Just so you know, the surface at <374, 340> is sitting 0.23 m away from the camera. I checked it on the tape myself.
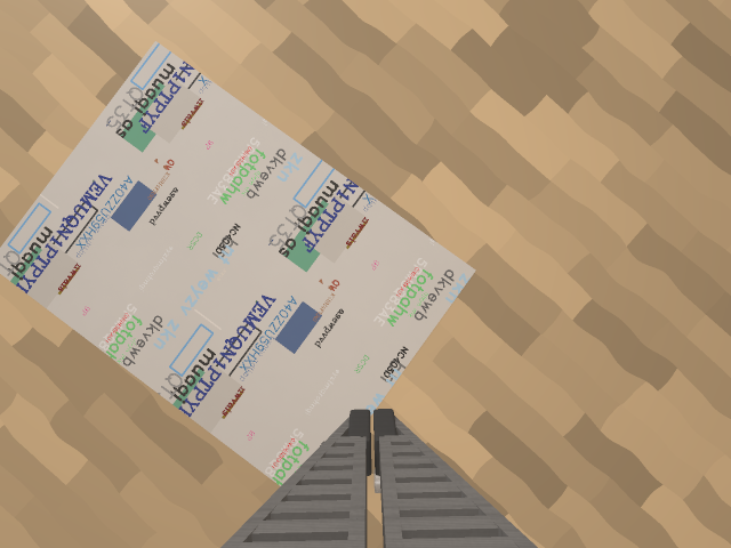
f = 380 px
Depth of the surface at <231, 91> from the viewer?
0.238 m
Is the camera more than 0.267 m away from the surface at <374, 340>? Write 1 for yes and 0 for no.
0
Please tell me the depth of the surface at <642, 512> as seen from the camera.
0.224 m
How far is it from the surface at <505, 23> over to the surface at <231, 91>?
0.175 m
